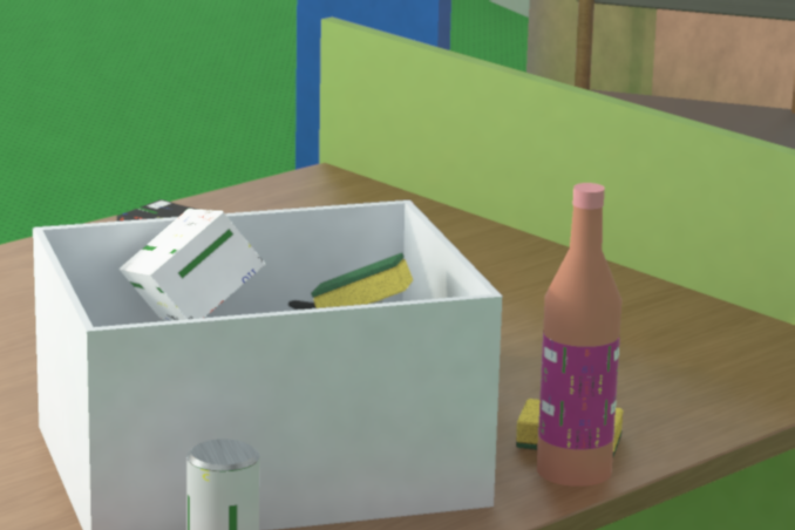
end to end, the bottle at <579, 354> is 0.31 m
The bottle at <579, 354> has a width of 0.08 m.
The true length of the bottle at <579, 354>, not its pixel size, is 0.31 m.
